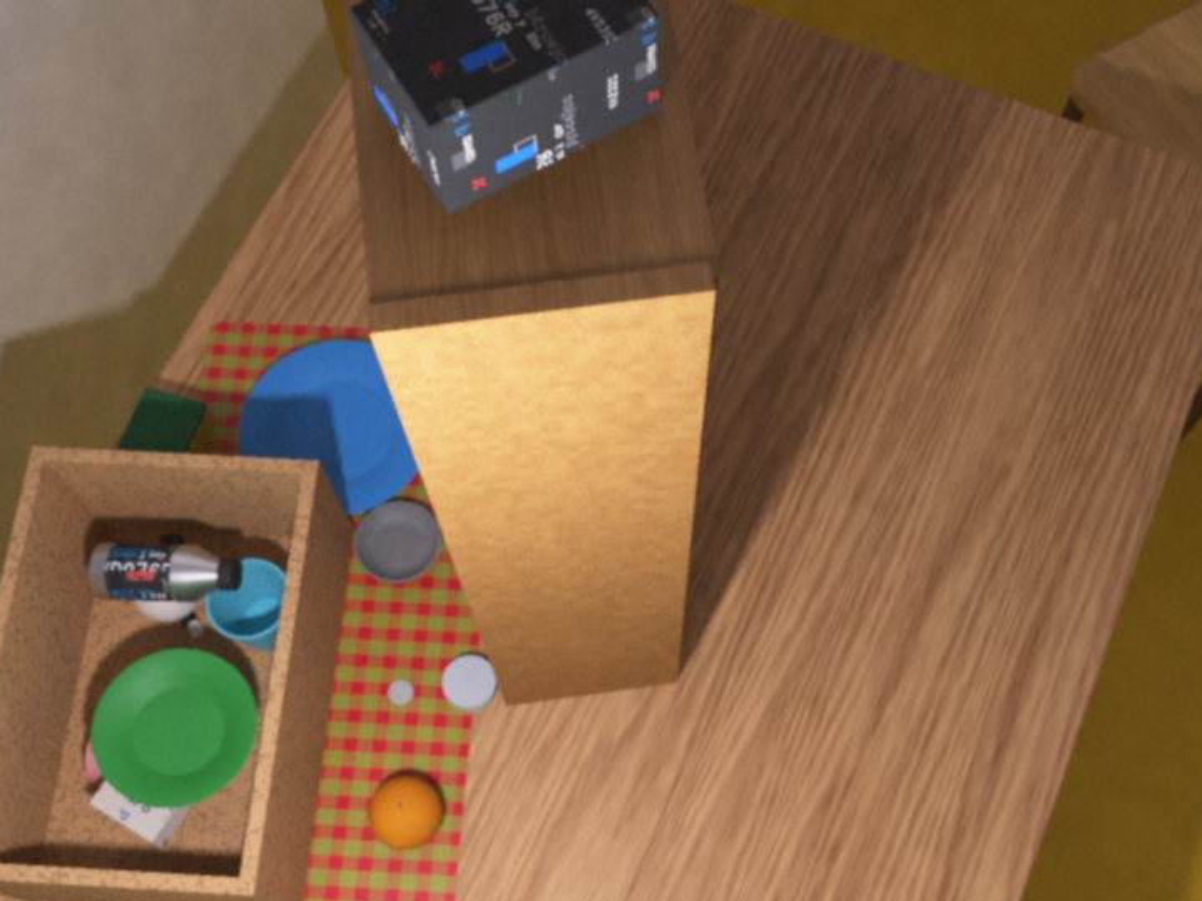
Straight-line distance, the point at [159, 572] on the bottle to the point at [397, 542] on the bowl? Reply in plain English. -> ~0.24 meters
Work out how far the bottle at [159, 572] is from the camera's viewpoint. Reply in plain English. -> Roughly 1.26 meters from the viewpoint.
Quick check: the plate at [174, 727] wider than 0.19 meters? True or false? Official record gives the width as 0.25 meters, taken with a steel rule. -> True.
